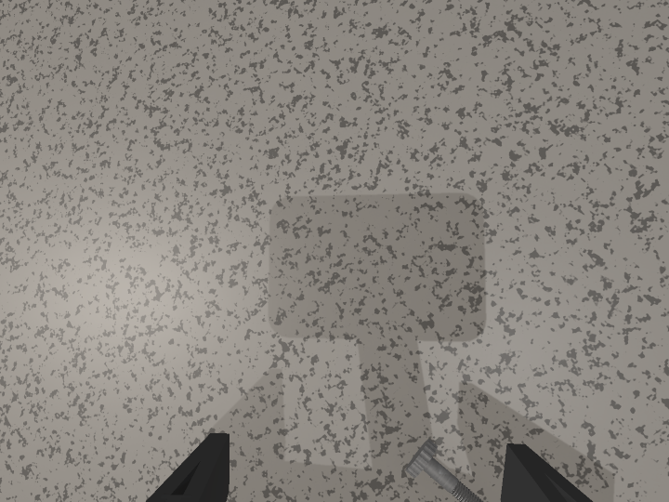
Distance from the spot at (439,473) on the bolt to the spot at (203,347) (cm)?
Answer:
11 cm
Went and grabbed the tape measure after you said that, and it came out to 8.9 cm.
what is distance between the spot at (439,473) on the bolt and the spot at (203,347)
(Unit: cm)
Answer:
8.9 cm
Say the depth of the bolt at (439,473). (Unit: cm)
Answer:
14.6 cm
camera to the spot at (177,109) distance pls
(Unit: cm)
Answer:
19.4 cm
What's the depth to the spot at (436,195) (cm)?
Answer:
16.5 cm
